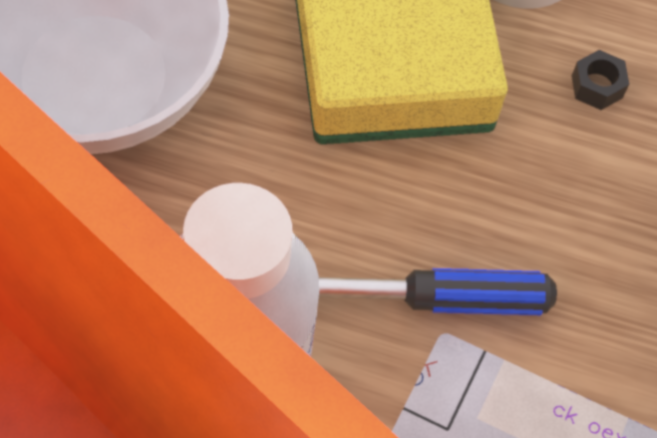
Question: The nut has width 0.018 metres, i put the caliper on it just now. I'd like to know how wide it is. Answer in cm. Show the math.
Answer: True size ≈ 1.8 cm (your figure)
No estimate is needed, so the answer is 1.8 cm.
